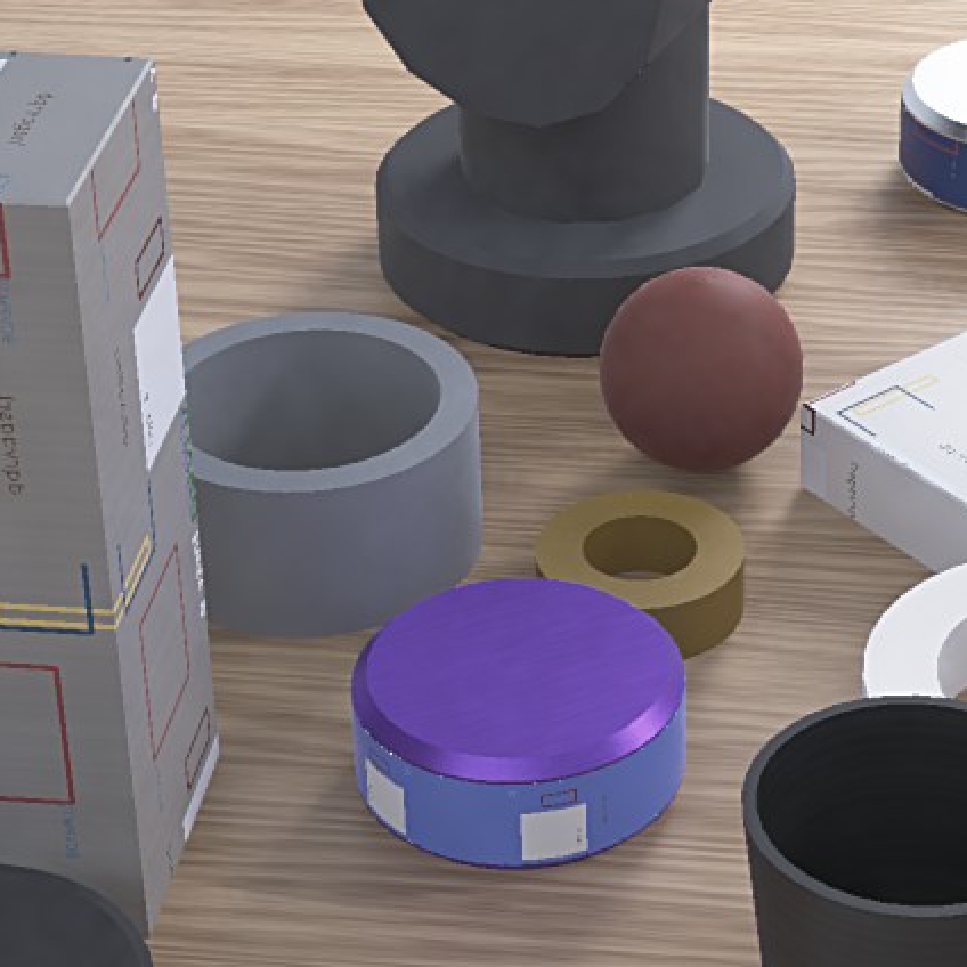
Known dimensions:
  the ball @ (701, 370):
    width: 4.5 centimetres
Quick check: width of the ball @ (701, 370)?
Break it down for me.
Real size ~ 4.5 cm, as given
So the width is 4.5 cm.
